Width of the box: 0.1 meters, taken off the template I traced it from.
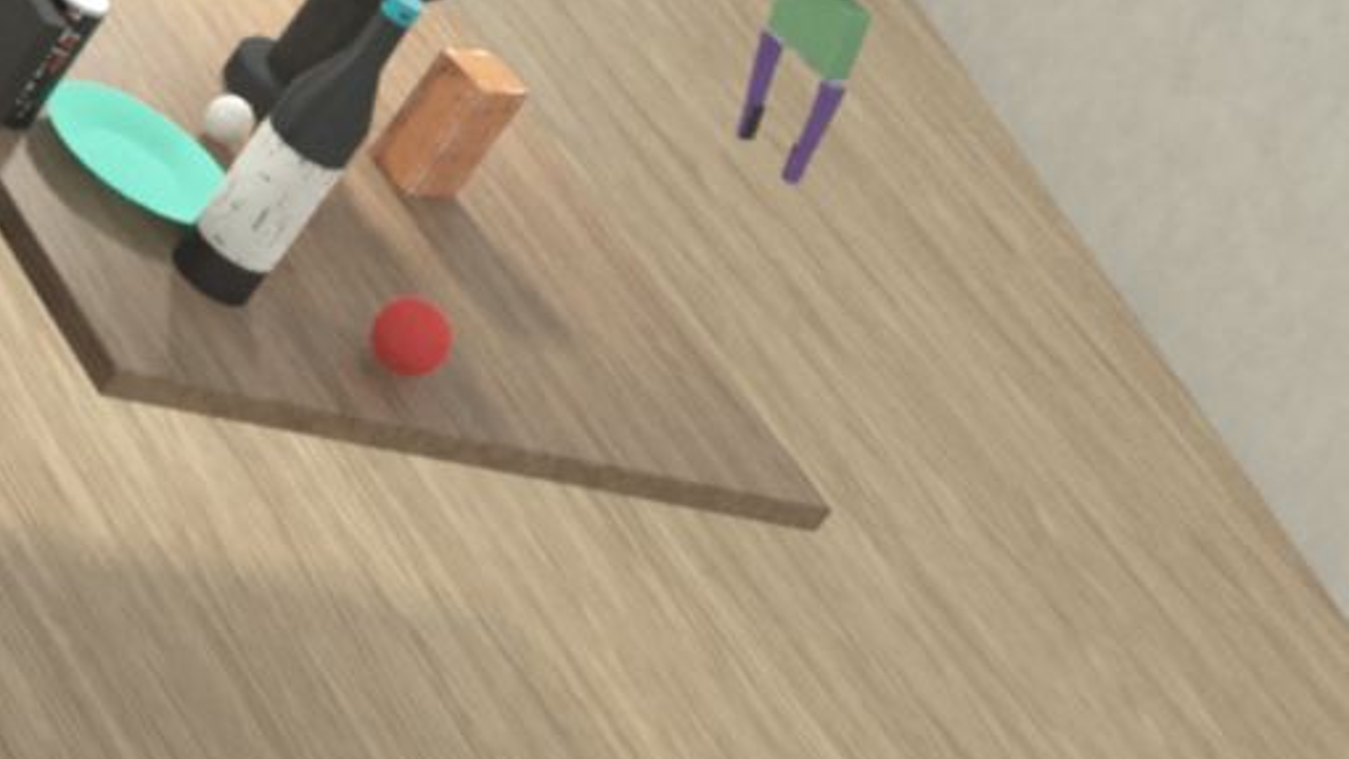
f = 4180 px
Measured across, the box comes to 0.1 meters.
